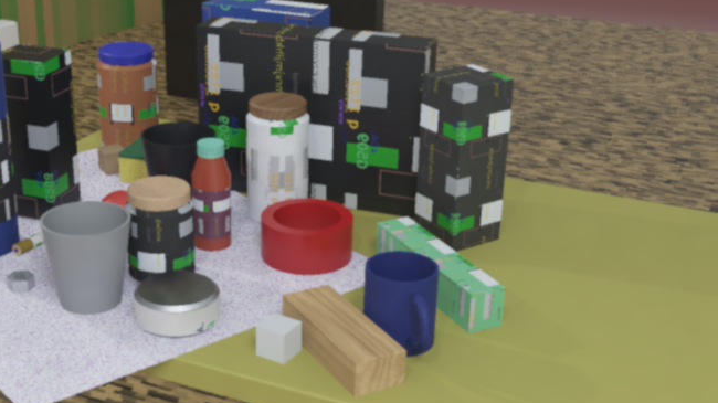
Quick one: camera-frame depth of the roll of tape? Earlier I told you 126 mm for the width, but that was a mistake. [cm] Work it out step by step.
Real span ≈ 10.0 cm
Opposite edges: (261, 236), (352, 236)
Span in the image = 352 - 261 = 91 px
Focal length ≈ 1120 px
Depth = focal length · real span / span in the image = 1120 · 10.0 / 91 = 123.1 cm
